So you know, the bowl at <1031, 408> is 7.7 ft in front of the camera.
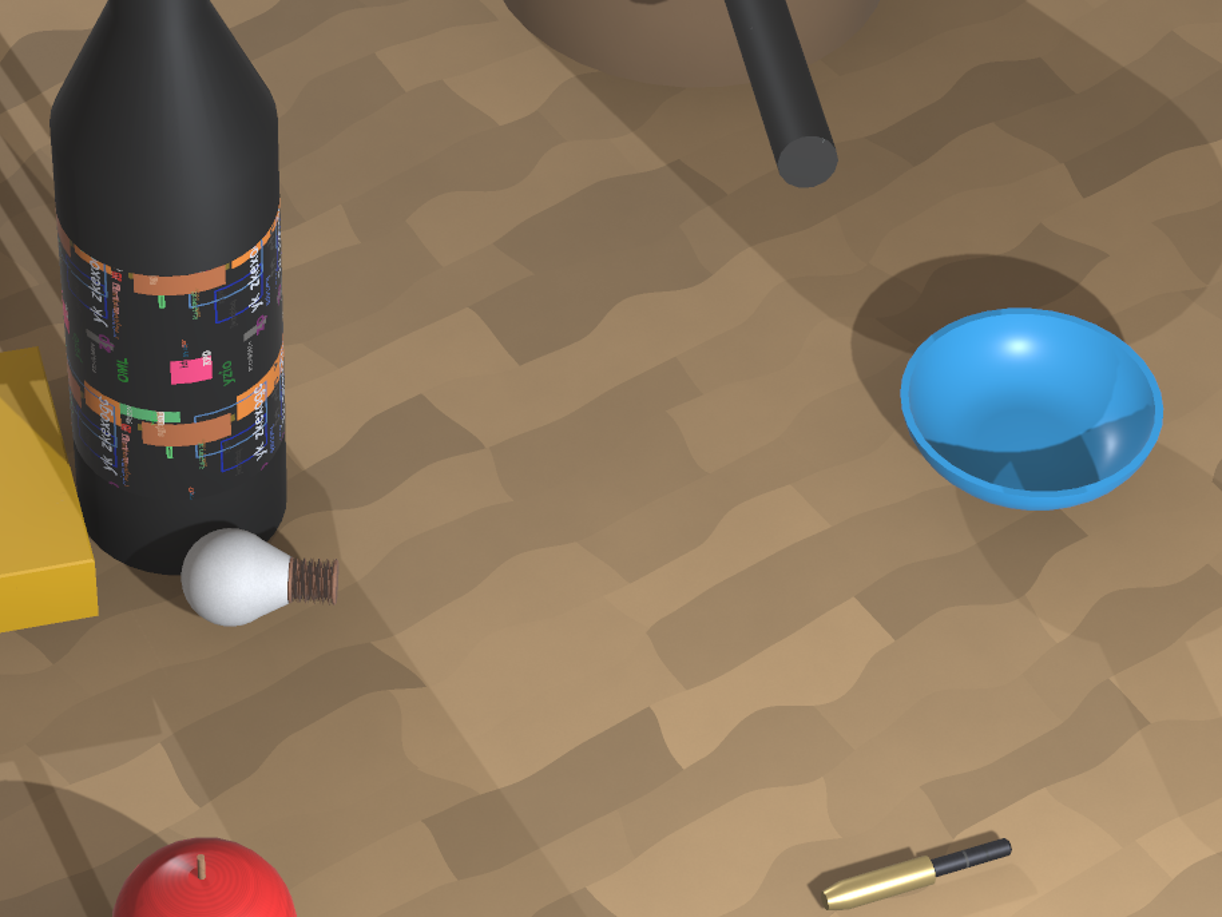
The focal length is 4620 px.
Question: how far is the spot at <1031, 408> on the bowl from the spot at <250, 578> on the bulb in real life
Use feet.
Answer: Straight line: 1.4 ft.

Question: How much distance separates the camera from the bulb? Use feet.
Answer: It's 7.2 ft away.

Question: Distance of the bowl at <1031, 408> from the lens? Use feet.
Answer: 7.7 ft from the camera.

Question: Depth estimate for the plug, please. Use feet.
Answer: Depth: 7 ft.

